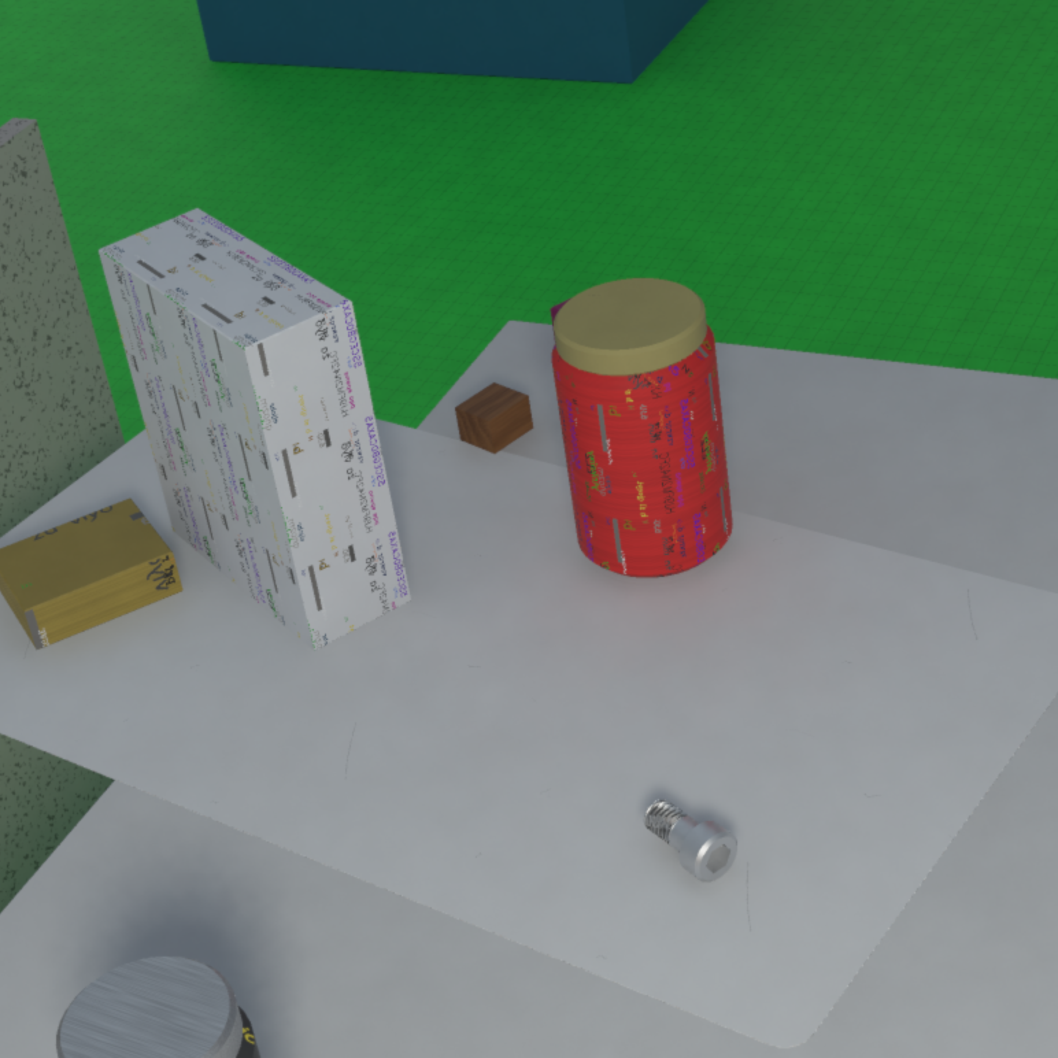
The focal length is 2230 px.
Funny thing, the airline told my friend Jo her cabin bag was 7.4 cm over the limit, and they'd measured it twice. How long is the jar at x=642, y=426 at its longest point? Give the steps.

Distance from the camera ≈ 114.6 cm
Opposite edges: (624, 280), (661, 576)
Apparent span = √((661 - 624)² + (576 - 280)²) = 298 px
Actual span = distance from the camera · apparent span / focal length = 114.6 · 298 / 2230 = 15.3 cm
